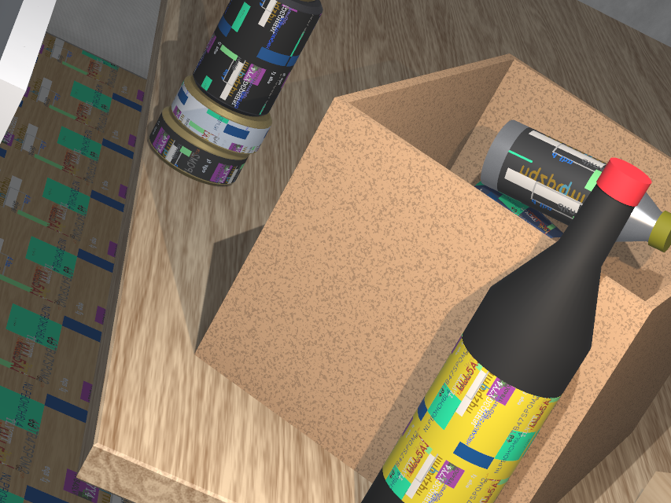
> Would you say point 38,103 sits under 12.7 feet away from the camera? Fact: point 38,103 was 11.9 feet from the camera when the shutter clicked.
Yes.
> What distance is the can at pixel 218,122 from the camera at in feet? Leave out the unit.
5
